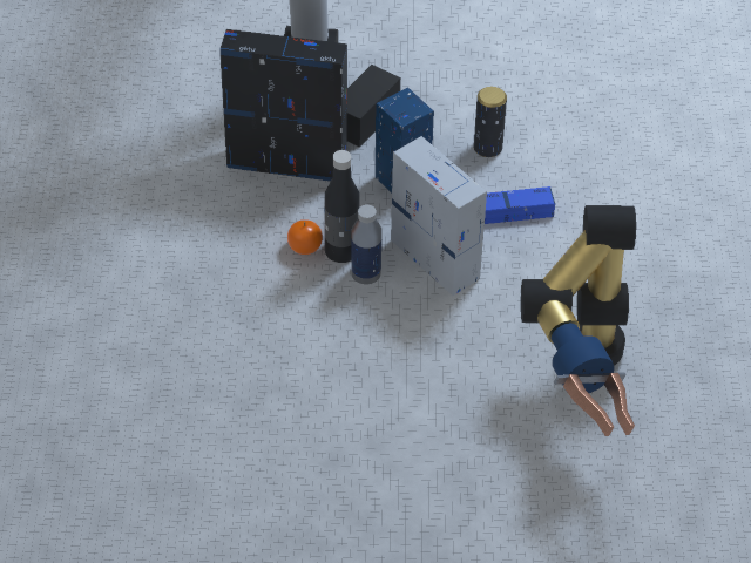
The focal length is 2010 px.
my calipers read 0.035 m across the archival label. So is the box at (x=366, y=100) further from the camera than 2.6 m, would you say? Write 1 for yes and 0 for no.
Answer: 1
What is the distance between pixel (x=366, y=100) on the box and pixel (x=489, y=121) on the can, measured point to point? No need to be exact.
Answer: about 0.2 m
